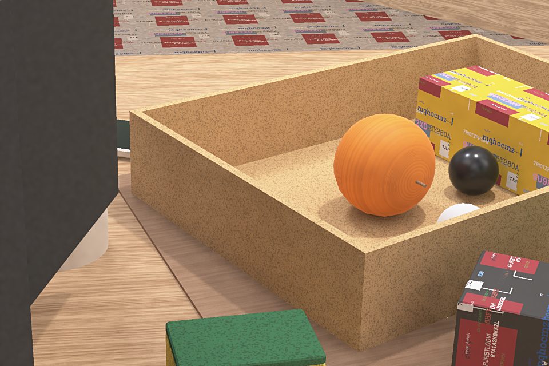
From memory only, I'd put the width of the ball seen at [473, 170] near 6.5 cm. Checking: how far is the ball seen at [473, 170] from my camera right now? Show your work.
Physical size ≈ 4.2 cm
Edges: (456, 188), (491, 152)
Apparent size = sqrt((491 - 456)^2 + (188 - 152)^2) = 50 px
Focal length ≈ 1210 px
Distance from the camera = focal length * physical size / apparent size = 1210 * 4.2 / 50 = 101.6 cm
